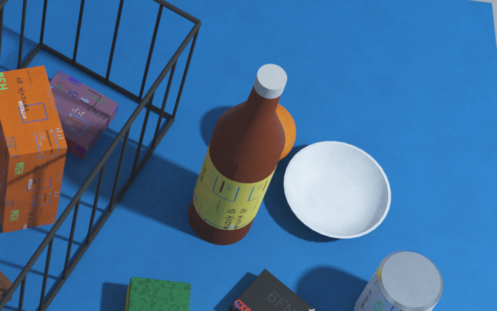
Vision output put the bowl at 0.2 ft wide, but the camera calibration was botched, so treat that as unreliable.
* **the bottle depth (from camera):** 4.8 ft
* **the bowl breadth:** 0.4 ft
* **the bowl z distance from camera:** 5.6 ft
